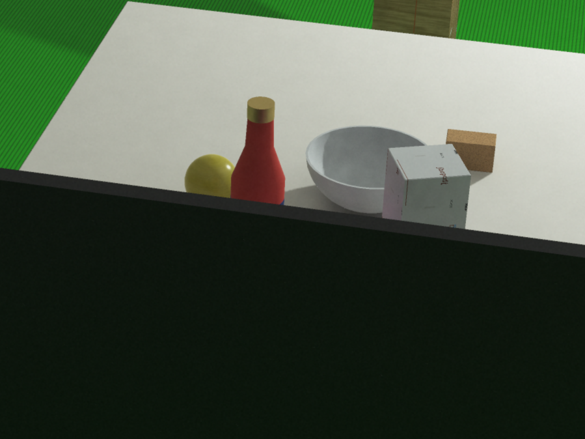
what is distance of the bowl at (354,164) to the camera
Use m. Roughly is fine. 2.2
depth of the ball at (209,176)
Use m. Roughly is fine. 2.1
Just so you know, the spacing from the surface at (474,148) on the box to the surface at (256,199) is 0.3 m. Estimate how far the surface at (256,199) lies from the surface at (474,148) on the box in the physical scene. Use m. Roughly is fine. 0.3
